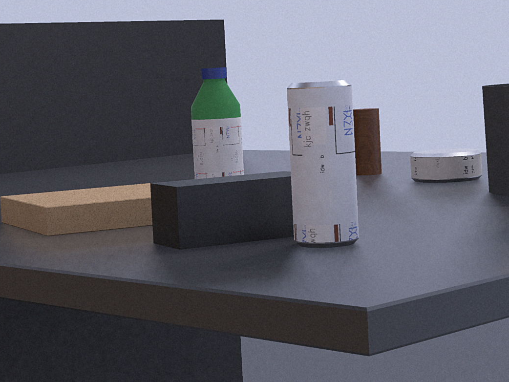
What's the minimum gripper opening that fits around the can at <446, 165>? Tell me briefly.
Something like 0.039 metres.

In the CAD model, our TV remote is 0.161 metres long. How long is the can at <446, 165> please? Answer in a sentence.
It measures roughly 0.083 metres.

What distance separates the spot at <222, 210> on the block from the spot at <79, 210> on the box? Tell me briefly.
Around 0.196 metres, point to point.

